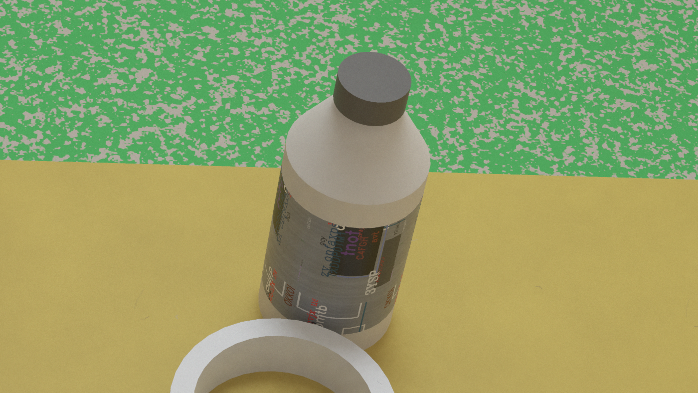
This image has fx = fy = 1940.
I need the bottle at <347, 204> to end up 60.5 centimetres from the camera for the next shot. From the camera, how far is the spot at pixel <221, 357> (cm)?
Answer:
Around 81.8 centimetres
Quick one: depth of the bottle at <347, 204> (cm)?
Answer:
Around 78.6 centimetres
